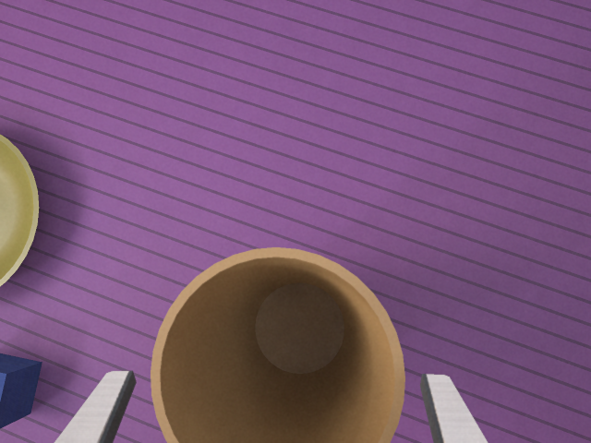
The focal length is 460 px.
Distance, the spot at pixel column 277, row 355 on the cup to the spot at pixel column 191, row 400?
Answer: 9.3 centimeters
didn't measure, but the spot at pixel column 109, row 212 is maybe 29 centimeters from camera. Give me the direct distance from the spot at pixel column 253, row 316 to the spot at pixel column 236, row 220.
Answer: 5.5 centimeters
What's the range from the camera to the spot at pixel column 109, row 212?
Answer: 26.4 centimeters
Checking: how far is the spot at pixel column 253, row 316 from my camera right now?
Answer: 24 centimeters
